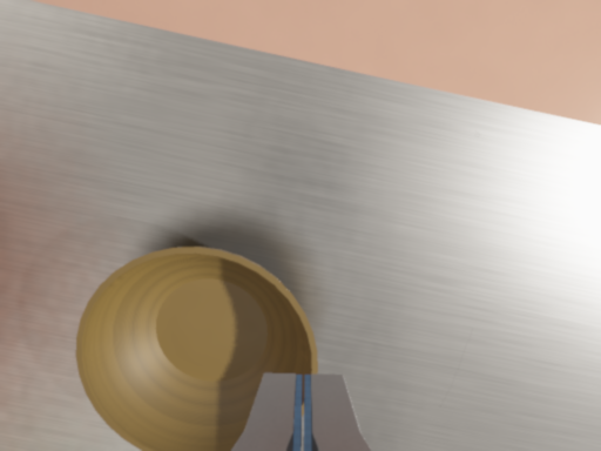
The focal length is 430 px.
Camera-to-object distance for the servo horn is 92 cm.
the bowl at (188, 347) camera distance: 25 cm
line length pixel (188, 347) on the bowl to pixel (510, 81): 22 cm
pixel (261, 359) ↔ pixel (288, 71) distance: 16 cm
